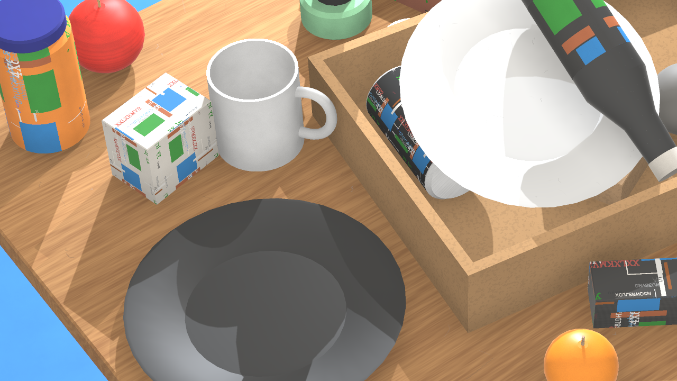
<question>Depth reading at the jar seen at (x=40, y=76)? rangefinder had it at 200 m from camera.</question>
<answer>200 m can't be right. It looks like about 1.66 m.</answer>
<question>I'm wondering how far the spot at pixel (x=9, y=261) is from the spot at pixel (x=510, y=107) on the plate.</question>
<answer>approximately 1.21 m</answer>
